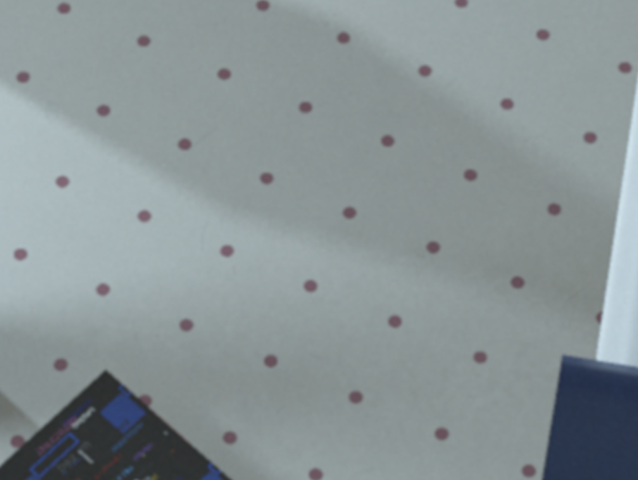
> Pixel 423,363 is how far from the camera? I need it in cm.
177 cm
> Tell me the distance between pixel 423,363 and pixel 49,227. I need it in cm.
20 cm
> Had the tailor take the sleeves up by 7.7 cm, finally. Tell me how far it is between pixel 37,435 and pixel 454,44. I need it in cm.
31 cm
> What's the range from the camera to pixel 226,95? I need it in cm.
184 cm
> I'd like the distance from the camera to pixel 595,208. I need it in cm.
181 cm
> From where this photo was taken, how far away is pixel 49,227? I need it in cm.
180 cm
